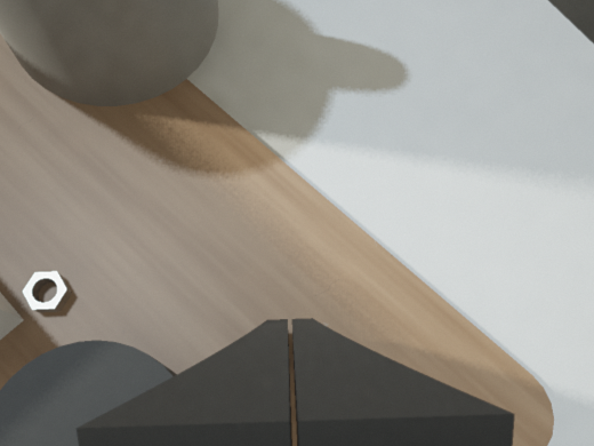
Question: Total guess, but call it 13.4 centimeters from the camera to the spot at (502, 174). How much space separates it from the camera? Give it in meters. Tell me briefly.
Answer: Around 0.172 meters.

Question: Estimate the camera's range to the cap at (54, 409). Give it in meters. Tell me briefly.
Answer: It's 0.11 meters away.

